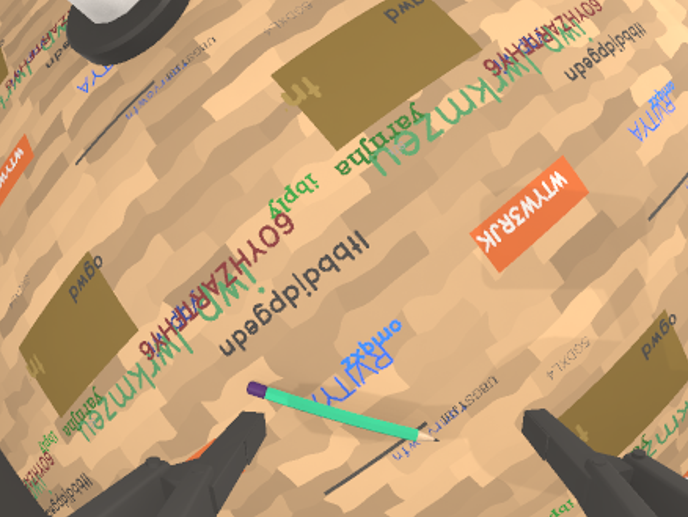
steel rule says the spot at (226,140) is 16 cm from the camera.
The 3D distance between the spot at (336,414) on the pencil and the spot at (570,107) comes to 17.3 cm.
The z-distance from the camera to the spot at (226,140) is 16 cm.
